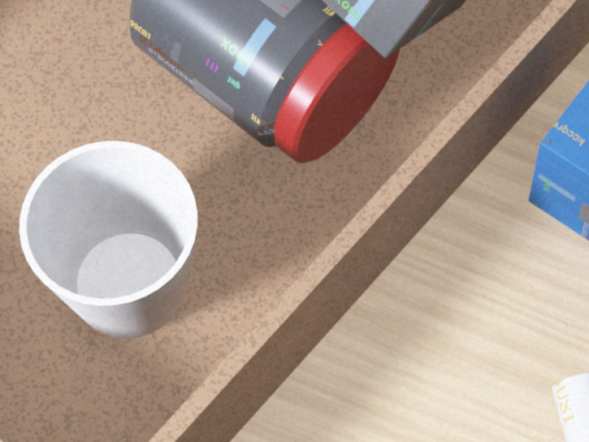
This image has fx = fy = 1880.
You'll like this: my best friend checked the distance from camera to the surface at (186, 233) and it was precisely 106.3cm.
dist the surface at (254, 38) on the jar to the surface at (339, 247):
13.2cm
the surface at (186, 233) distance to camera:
106.3cm
